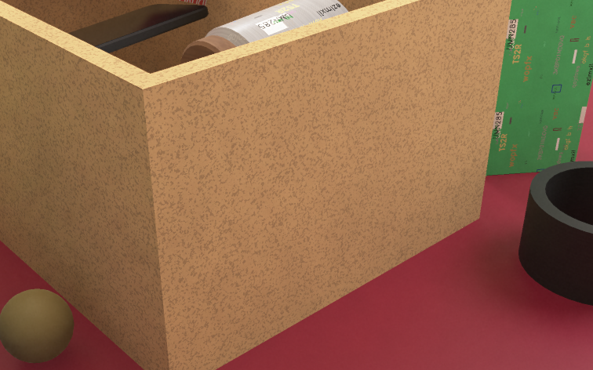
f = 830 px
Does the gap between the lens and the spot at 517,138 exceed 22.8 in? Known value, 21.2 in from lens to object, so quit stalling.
no
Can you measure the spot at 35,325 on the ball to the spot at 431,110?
I get 8.6 in.
